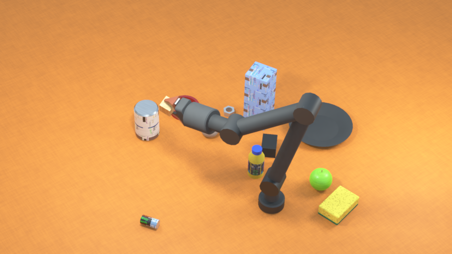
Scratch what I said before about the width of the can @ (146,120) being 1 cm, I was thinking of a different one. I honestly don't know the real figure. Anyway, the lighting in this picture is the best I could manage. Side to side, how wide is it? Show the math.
Distance ~ 291.4 cm
Endpoints: (134, 120), (158, 119)
Size in the image = sqrt((158 - 134)**2 + (120 - 119)**2) = 24 px
Focal length ~ 970 px
Actual size = distance * size in the image / focal length = 291.4 * 24 / 970 = 7.2 cm
